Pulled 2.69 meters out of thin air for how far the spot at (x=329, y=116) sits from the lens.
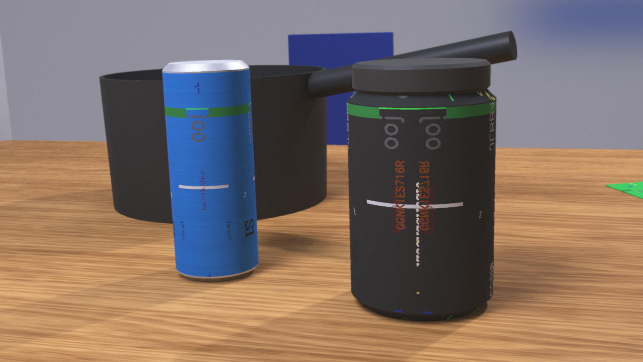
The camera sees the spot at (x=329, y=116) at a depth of 3.72 meters.
